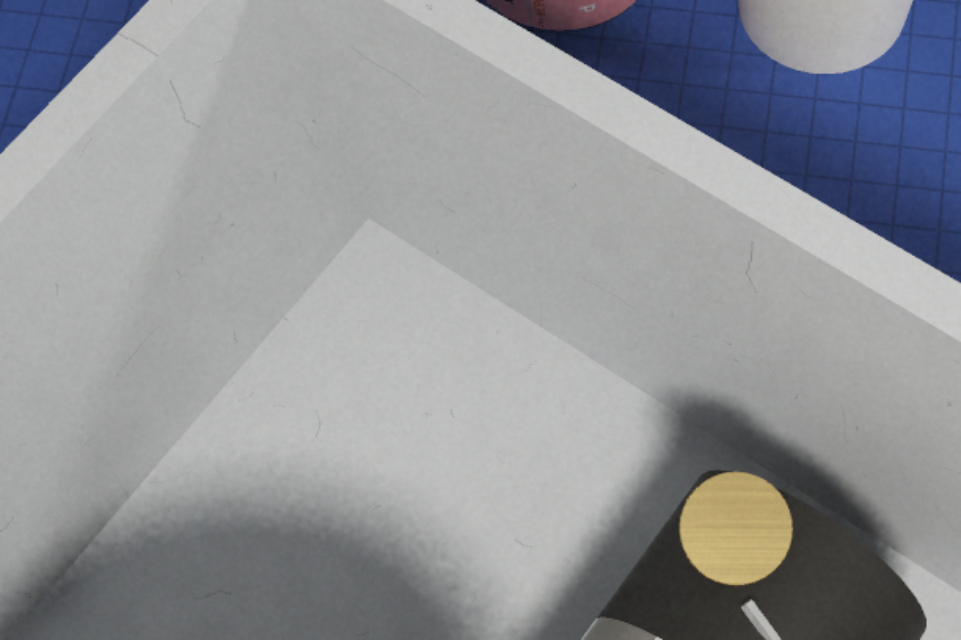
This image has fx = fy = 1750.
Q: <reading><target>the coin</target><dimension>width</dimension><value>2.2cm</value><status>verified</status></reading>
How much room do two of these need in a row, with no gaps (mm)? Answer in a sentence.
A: That comes to 44 millimetres.
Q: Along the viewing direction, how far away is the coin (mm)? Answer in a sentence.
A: The depth is 345 millimetres.
